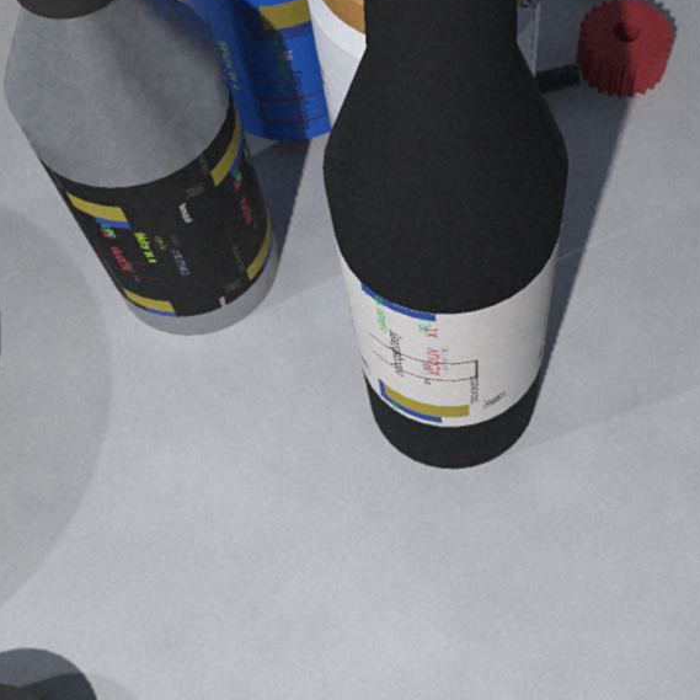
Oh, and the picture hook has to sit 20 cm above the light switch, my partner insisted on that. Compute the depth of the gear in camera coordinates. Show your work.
Real size ≈ 3.7 cm
Edge pixels: (578, 41), (668, 54)
Apparent size = √((668 − 578)² + (54 − 41)²) = 91 px
Focal length ≈ 1080 px
Depth = focal length × real size ÷ apparent size = 1080 × 3.7 ÷ 91 = 43.9 cm
